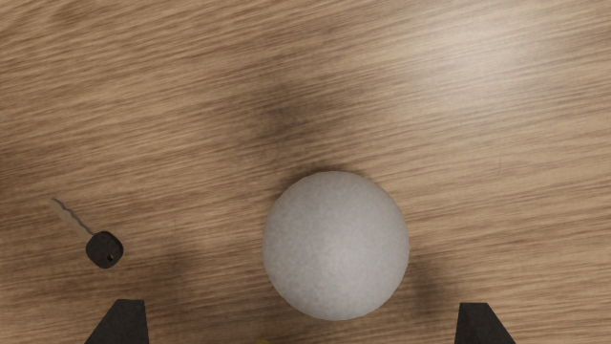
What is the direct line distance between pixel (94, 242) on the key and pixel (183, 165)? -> 71 millimeters.
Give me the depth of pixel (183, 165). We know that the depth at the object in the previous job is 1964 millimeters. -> 254 millimeters.
